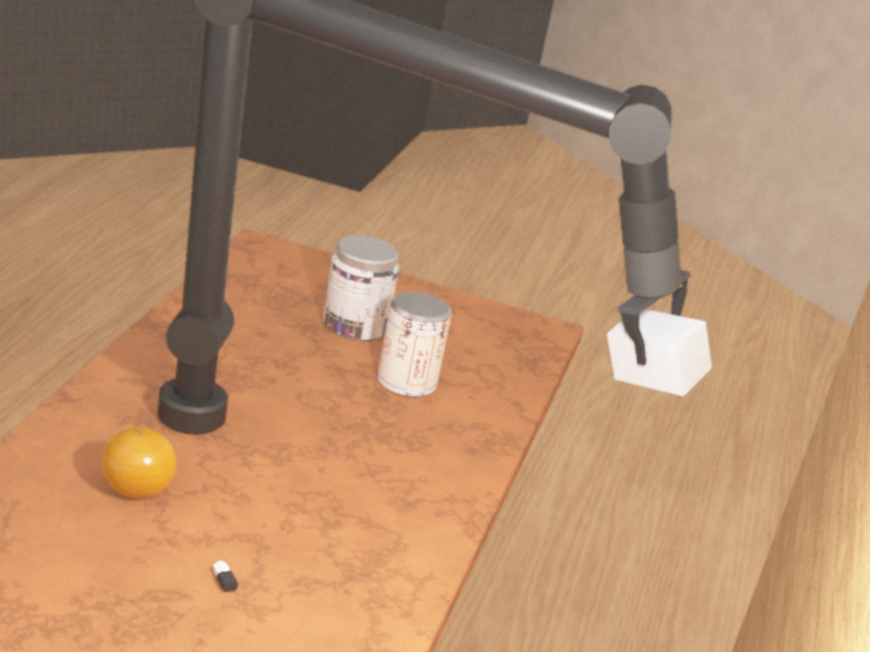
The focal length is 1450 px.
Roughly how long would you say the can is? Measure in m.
0.13 m
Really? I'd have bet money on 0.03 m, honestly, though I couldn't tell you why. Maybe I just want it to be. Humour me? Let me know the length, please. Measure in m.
0.13 m
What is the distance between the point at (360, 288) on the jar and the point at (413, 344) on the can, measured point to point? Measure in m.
0.14 m
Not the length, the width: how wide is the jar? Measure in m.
0.08 m
